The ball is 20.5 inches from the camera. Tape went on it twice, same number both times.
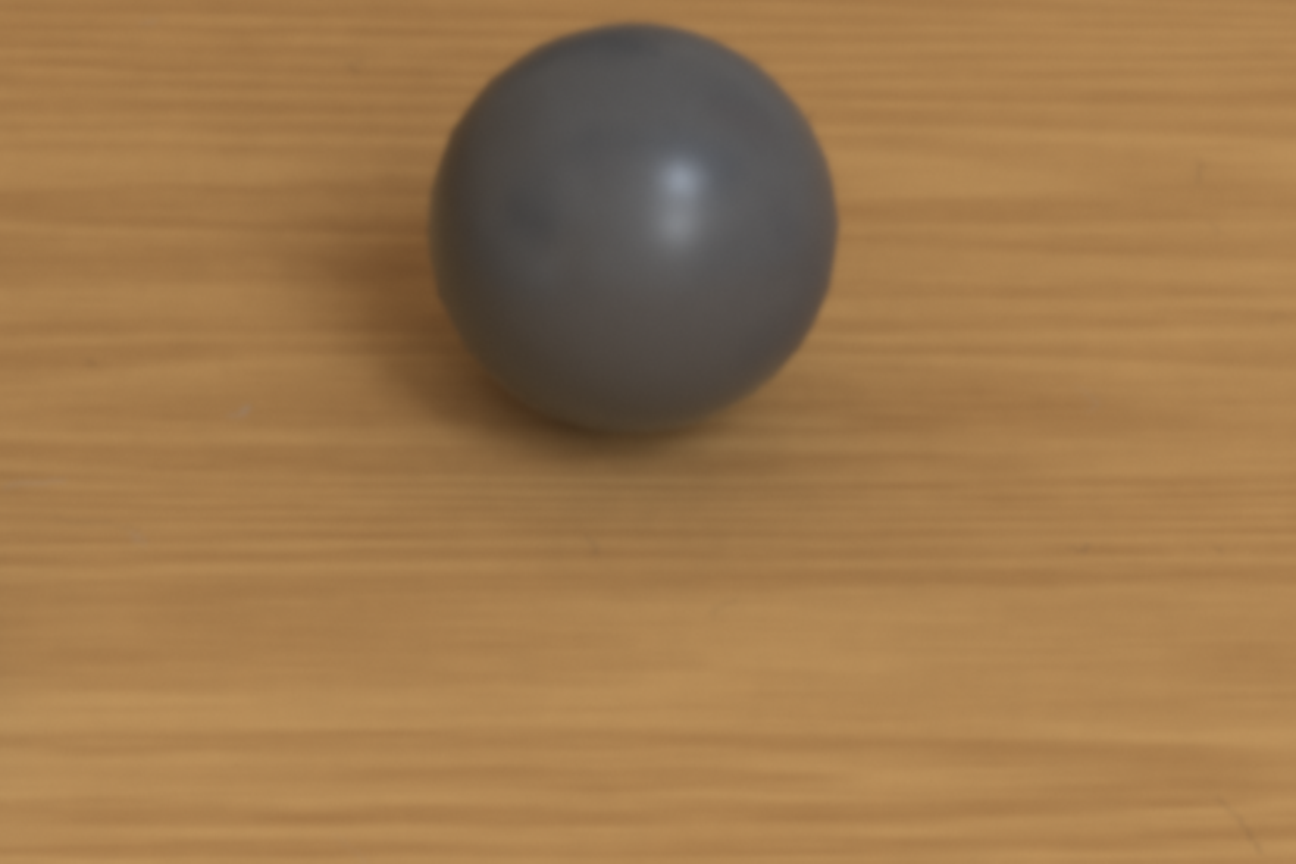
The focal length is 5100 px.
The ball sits 20.5 inches from the camera.
